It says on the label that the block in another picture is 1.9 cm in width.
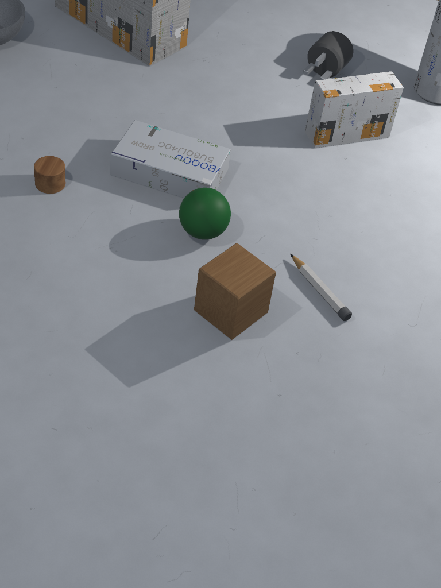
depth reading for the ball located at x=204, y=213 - 87 cm
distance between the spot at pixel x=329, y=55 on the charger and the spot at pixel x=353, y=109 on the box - 12 cm
